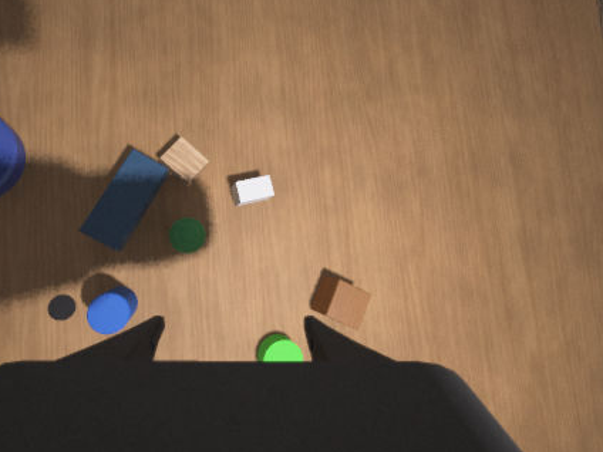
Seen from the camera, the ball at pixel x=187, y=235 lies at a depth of 29.4 cm.
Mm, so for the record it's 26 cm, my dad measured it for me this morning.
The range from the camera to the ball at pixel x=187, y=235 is 26 cm.
